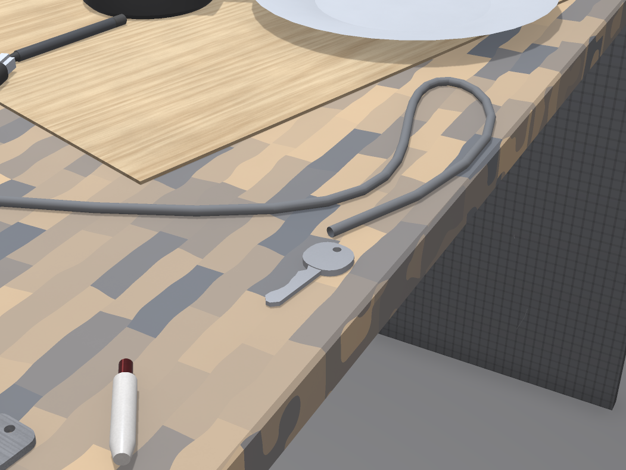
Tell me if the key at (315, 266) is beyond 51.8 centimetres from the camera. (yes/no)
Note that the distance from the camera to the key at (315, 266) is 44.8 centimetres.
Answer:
No
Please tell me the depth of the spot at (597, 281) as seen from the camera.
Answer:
125.2 centimetres
